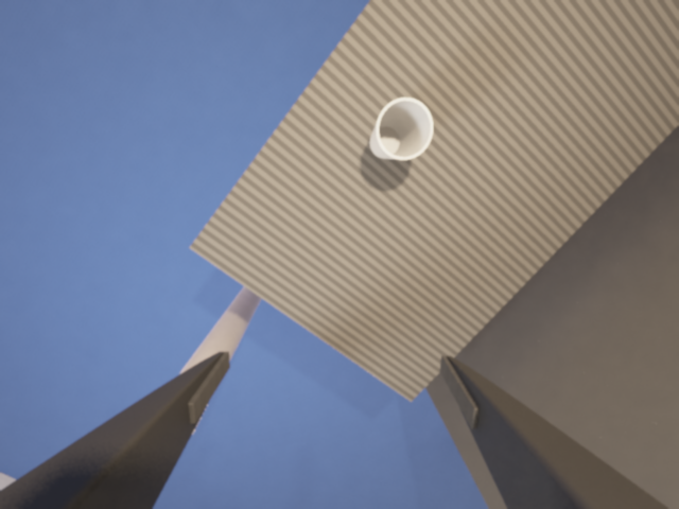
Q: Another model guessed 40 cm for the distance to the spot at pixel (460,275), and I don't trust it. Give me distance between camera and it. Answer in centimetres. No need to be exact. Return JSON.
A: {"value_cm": 55}
